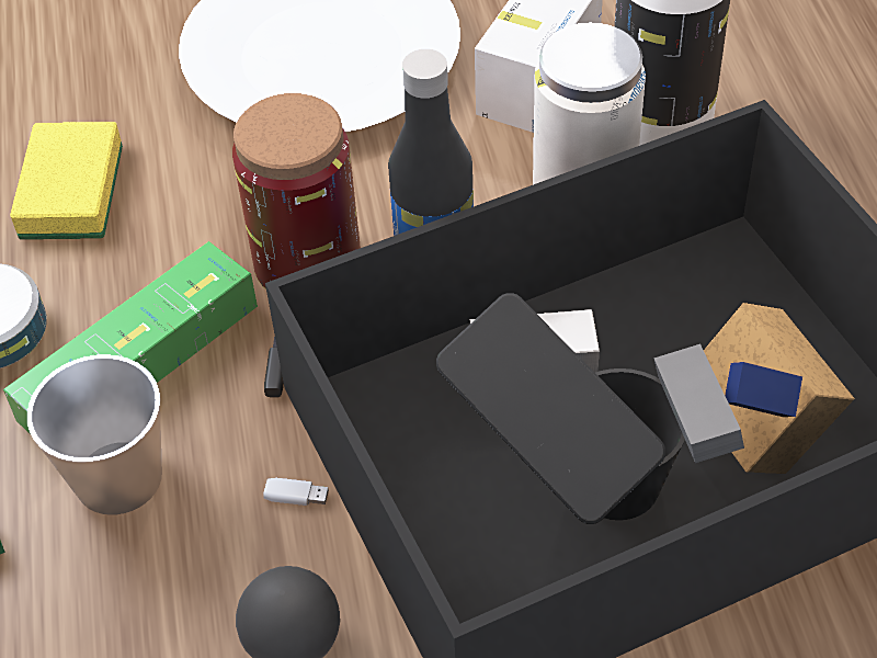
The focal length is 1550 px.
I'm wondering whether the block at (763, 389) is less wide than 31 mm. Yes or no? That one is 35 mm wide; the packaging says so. No.
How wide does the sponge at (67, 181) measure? About 94 mm.
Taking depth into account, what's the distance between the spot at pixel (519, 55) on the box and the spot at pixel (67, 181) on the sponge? About 468 mm.
